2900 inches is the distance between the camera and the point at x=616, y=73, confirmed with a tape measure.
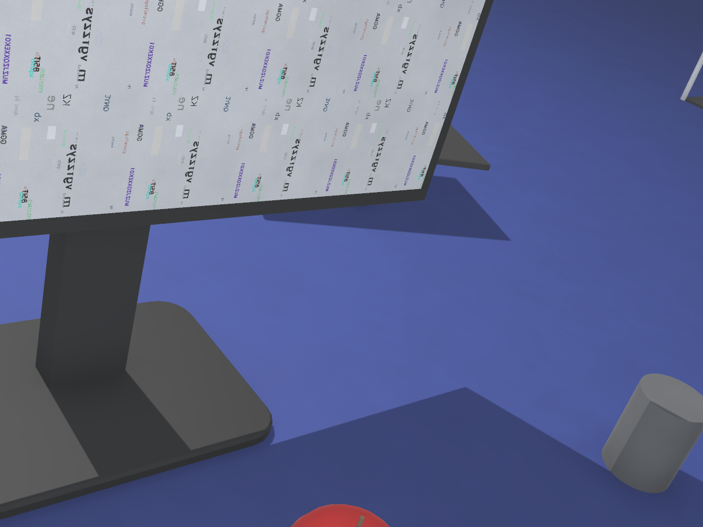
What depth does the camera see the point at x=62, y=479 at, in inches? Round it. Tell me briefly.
Approximately 20 inches.
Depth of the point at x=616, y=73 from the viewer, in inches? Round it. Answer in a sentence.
That 2900 inches doesn't fit this picture. I'd estimate 79 inches.
